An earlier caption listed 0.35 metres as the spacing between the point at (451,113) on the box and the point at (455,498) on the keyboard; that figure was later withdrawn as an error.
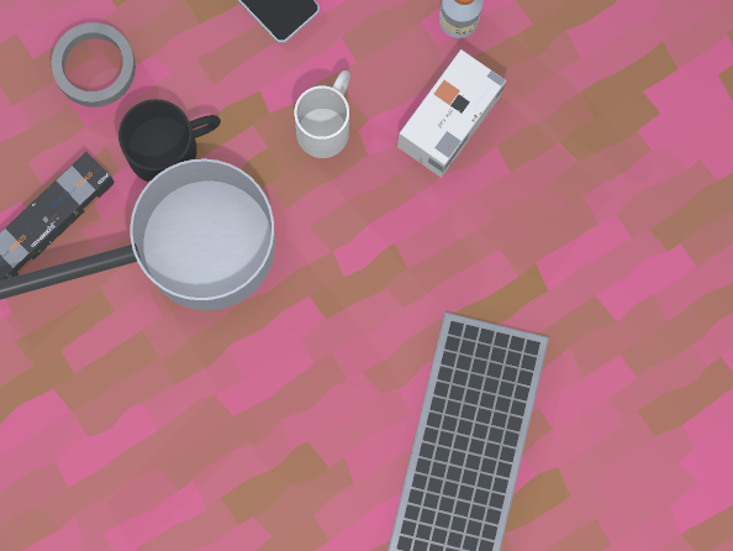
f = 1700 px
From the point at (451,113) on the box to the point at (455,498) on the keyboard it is 0.46 metres.
